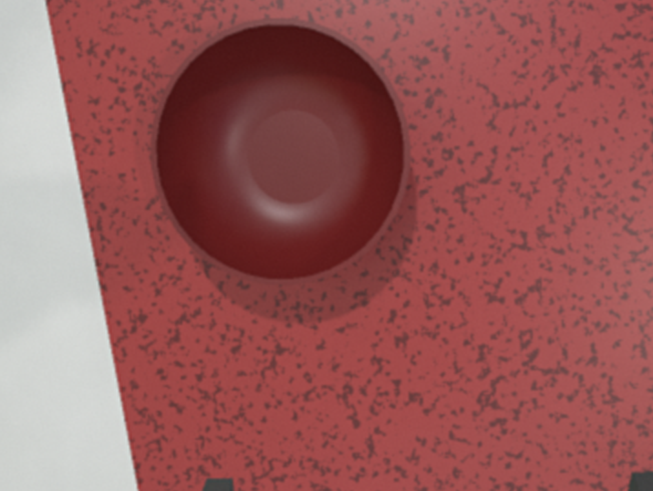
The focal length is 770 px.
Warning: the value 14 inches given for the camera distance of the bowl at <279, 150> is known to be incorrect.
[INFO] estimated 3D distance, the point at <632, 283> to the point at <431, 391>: 5 inches
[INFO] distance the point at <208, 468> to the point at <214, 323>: 3 inches
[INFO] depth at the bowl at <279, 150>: 17 inches
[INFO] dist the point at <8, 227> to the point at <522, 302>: 12 inches
